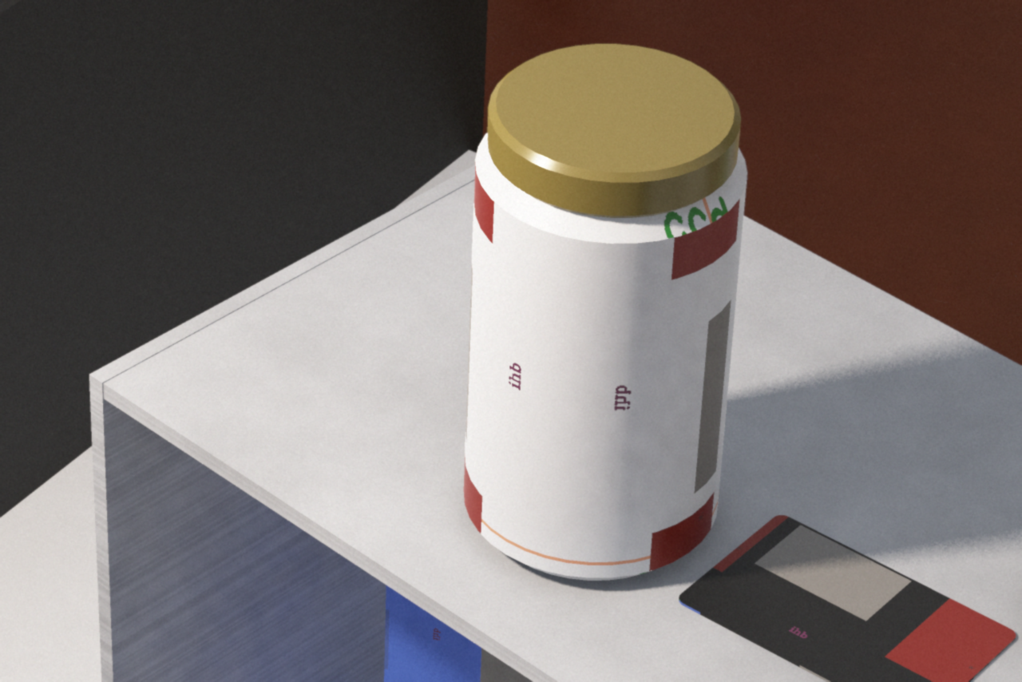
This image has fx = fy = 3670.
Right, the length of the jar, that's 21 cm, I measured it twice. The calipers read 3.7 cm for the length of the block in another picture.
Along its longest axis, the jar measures 21 cm.
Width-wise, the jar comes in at 10 cm.
